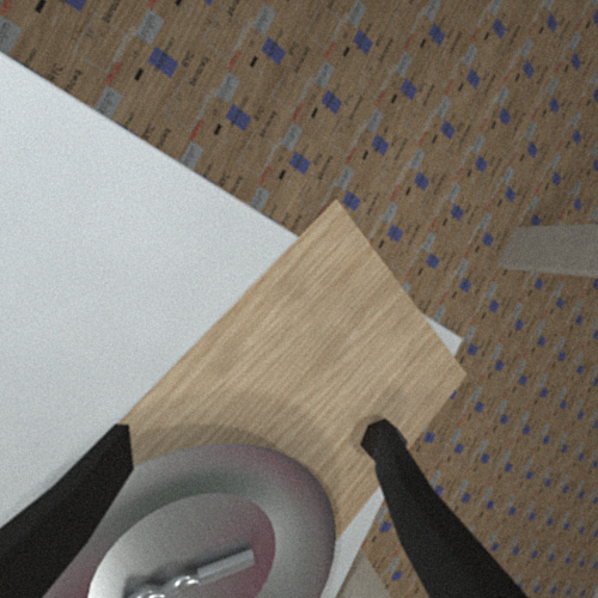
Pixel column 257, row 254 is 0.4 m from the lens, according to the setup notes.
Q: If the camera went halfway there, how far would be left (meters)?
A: 0.2 m
